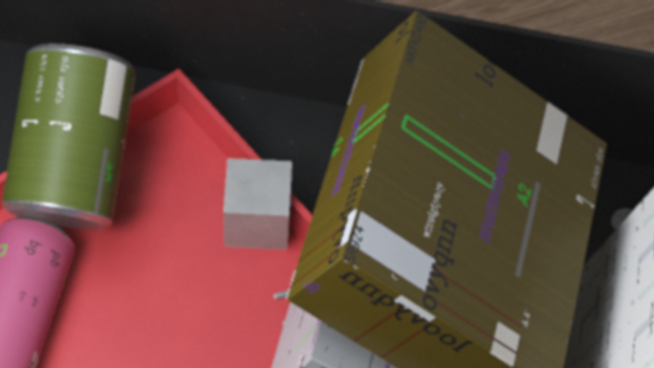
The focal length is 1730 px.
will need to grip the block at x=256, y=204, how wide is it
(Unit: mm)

around 43 mm

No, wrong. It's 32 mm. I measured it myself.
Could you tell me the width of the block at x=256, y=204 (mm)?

32 mm

